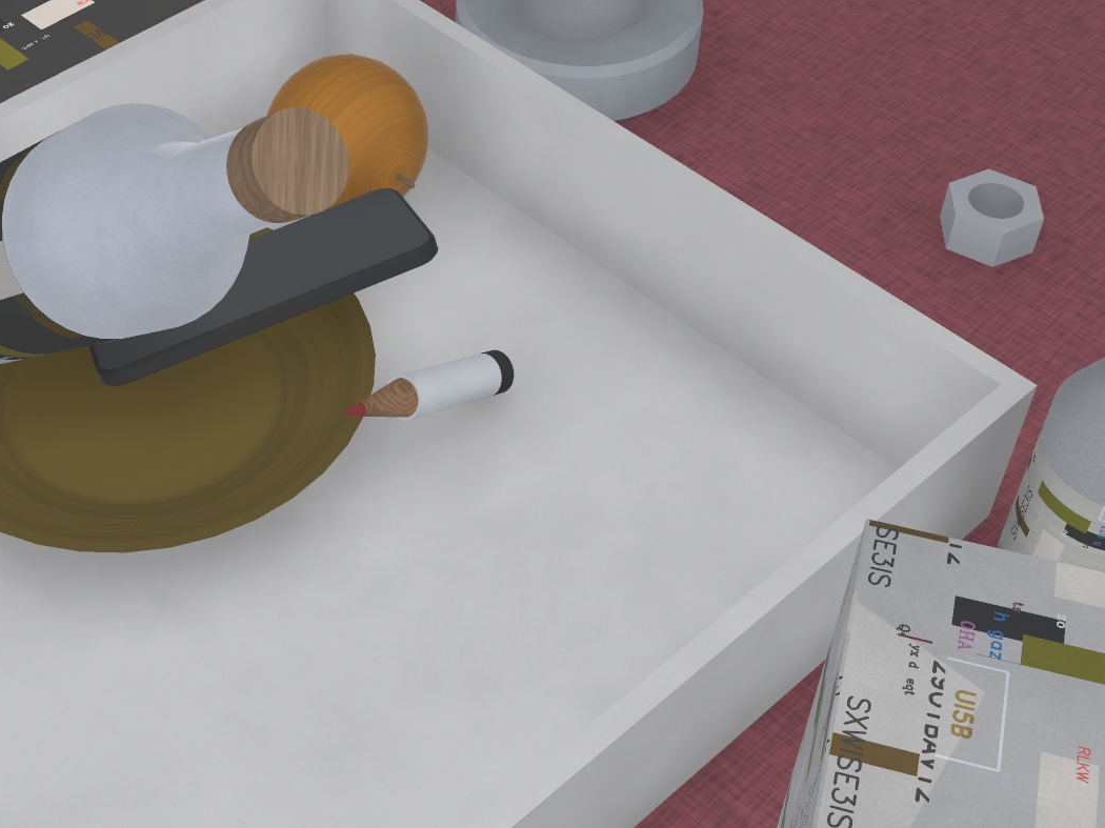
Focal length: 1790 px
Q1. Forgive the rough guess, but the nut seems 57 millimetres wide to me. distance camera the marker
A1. 712 millimetres.

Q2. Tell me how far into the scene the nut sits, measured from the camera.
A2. 797 millimetres.

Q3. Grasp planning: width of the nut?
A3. I'd put it at 43 millimetres.

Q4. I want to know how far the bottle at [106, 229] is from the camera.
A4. Maybe 560 millimetres.

